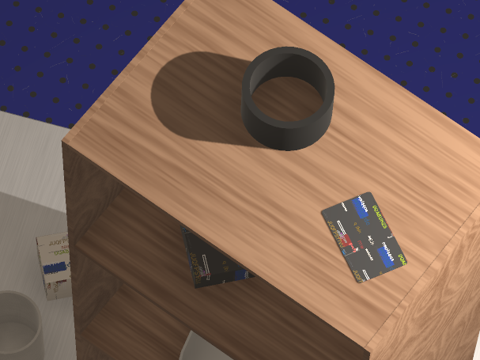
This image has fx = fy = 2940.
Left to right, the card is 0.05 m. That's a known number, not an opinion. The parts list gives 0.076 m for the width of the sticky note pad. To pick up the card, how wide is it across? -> 0.05 m
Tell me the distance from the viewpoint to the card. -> about 2.75 m
